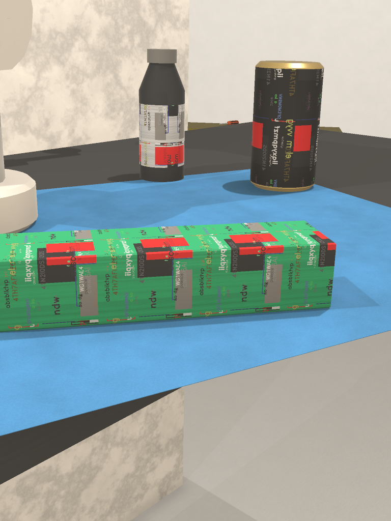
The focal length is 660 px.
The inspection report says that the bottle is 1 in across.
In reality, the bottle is 1 in wide.
